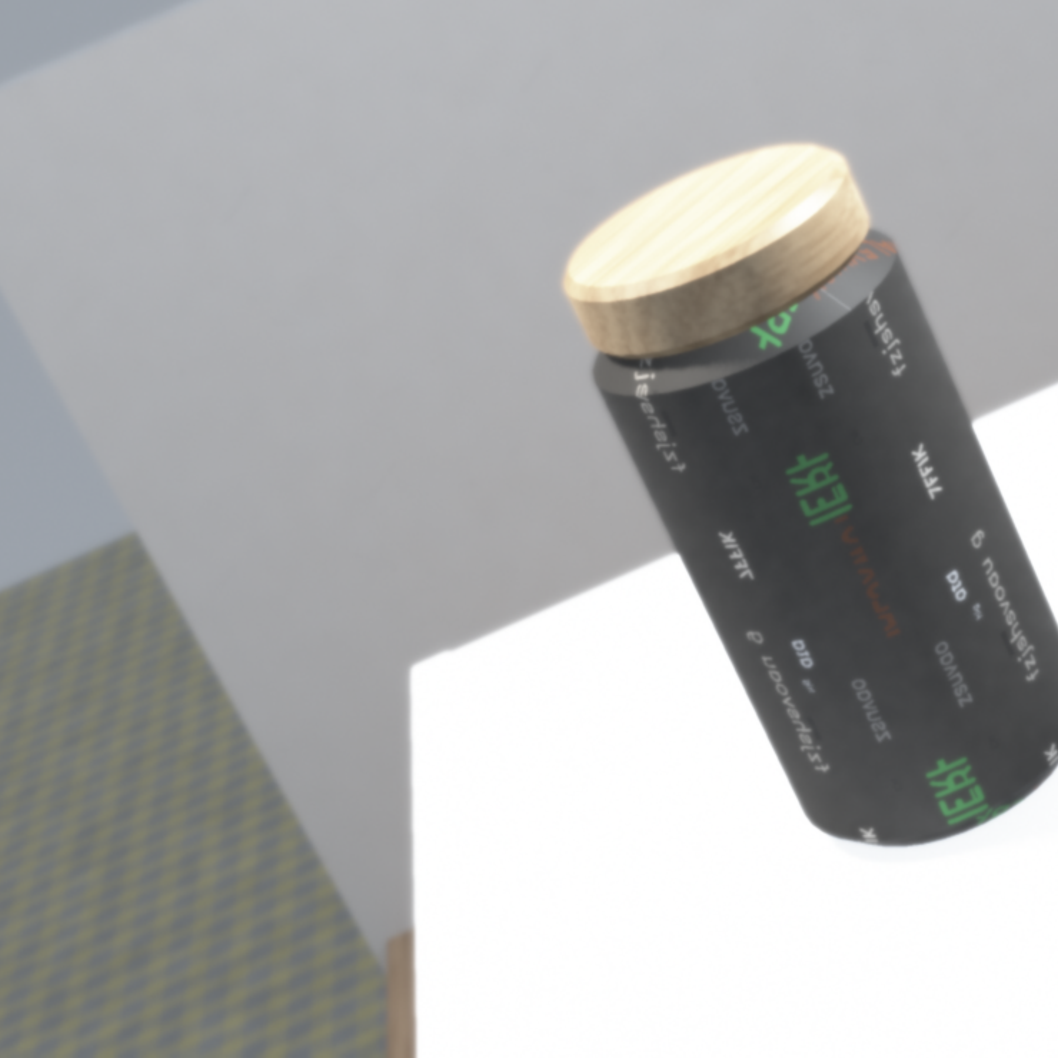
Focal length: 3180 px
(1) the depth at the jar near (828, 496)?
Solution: The depth is 57 centimeters.
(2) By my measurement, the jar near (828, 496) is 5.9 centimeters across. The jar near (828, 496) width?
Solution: 5.9 centimeters, as you mentioned.
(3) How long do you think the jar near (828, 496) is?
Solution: It's 13.3 centimeters long.
